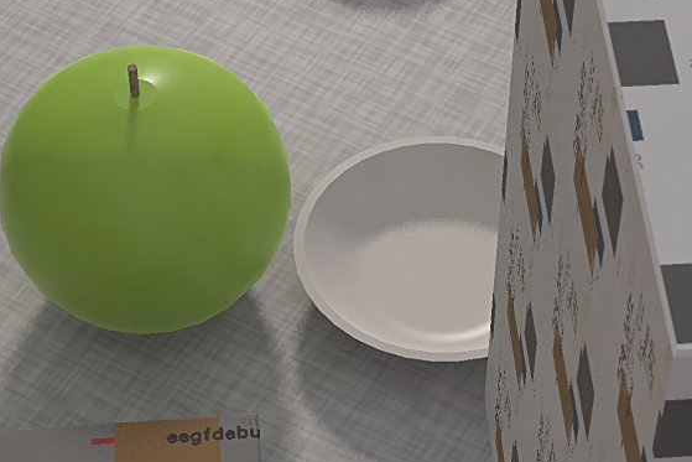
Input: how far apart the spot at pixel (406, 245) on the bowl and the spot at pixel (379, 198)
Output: approx. 1.8cm
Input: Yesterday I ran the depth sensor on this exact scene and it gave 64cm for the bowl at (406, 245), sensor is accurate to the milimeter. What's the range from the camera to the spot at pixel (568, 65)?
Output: approx. 41.7cm
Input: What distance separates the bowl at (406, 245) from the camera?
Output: 64cm
